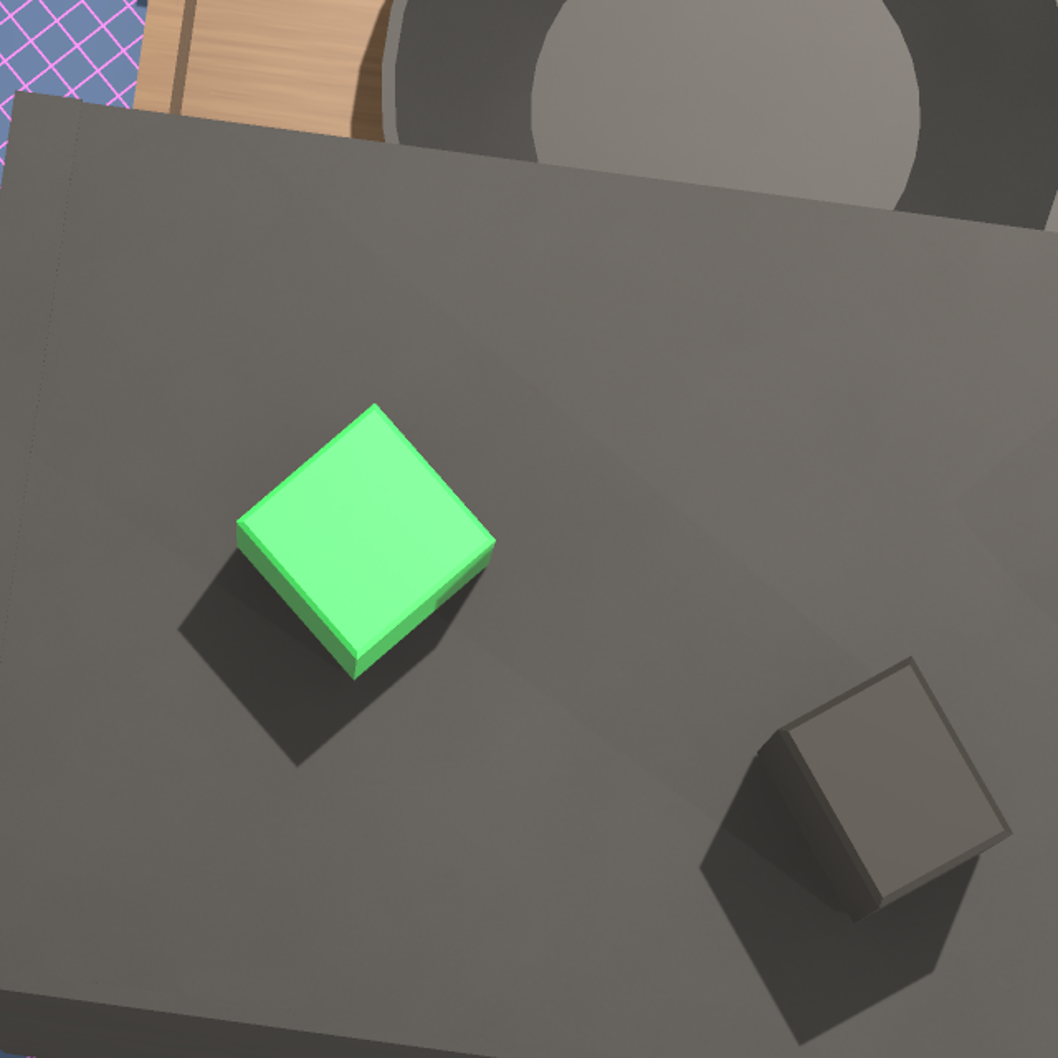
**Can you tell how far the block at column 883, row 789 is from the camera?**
It's about 102.2 centimeters away.

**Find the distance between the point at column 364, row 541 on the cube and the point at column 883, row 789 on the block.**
approx 11.6 centimeters

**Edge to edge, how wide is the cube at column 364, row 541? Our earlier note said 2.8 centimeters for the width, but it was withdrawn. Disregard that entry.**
Something like 4.1 centimeters.

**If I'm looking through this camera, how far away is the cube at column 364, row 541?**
Estimated at 104 centimeters.

